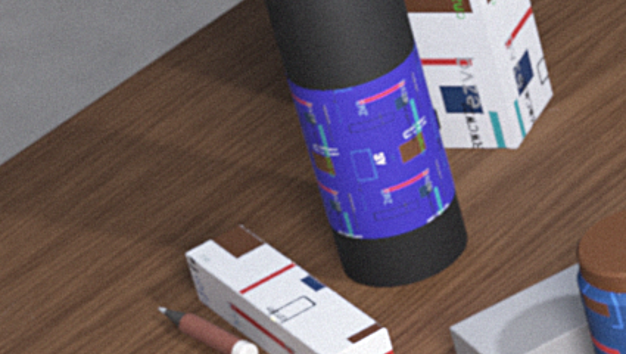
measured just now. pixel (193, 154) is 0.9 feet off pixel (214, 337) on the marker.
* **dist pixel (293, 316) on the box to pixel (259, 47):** 1.5 feet
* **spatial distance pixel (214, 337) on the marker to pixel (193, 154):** 0.9 feet
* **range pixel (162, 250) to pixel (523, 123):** 0.9 feet
